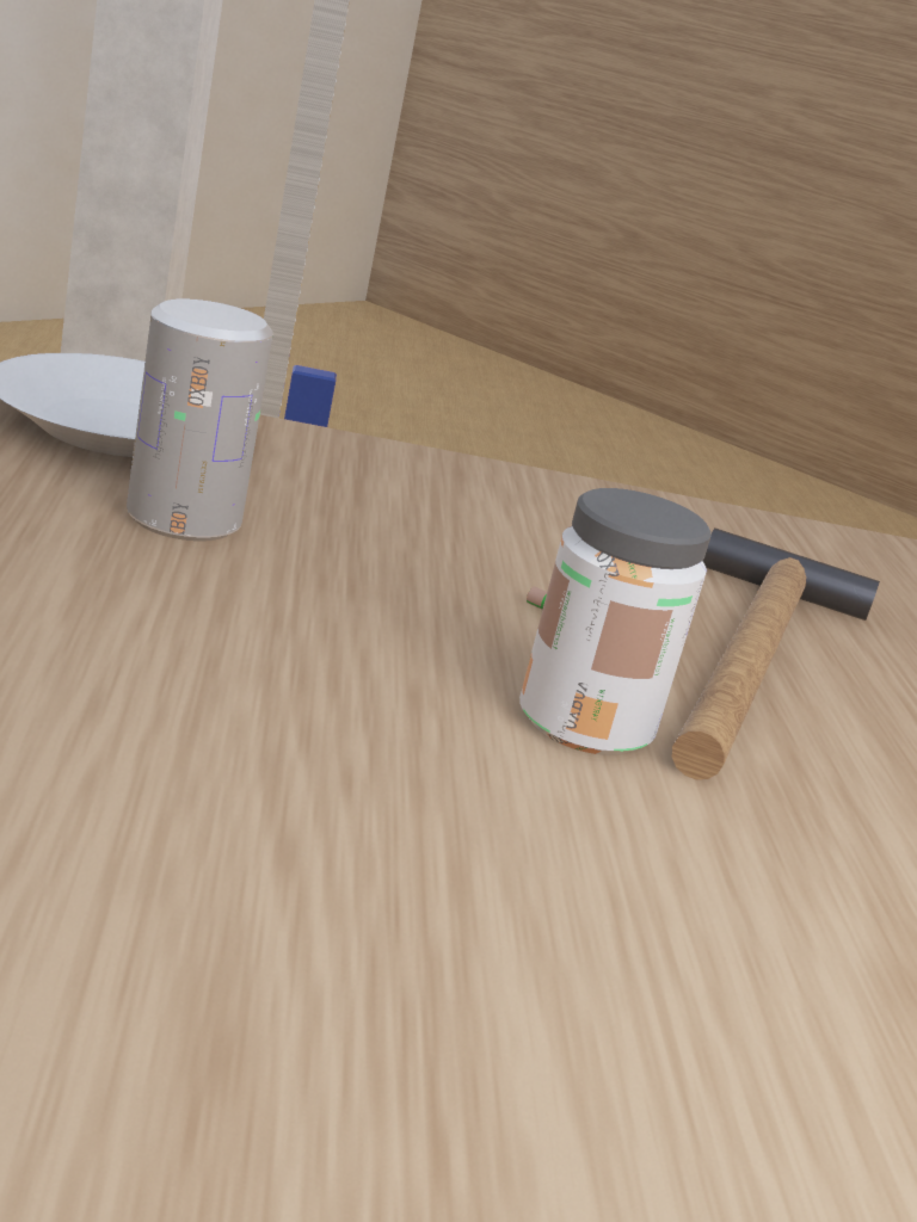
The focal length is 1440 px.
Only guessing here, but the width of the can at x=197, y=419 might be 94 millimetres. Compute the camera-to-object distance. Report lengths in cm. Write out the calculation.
Real span ≈ 6.4 cm
Edge pixels: (139, 412), (257, 429)
Apparent span = √((257 - 139)² + (429 - 412)²) = 119 px
Depth = focal length · real span / apparent span = 1440 · 6.4 / 119 = 77.4 cm
